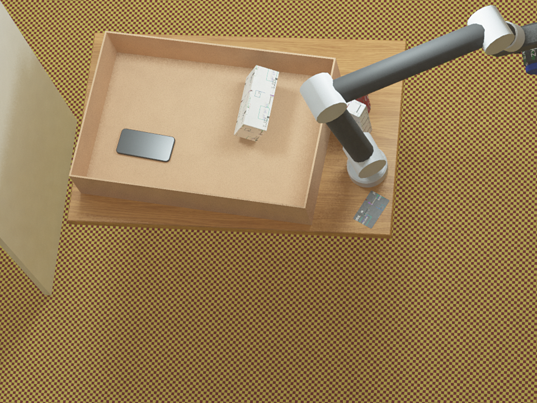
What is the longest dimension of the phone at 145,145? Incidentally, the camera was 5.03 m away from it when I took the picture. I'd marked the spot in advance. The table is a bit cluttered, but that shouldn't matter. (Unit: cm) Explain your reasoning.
Depth: about 503.0 cm (given)
Edge pixels: (119, 140), (172, 150)
Span in the image = sqrt((172 - 119)^2 + (150 - 140)^2) = 54 px
Focal length: about 1770 px
True span = depth * span in the image / focal length = 503.0 * 54 / 1770 = 15.3 cm
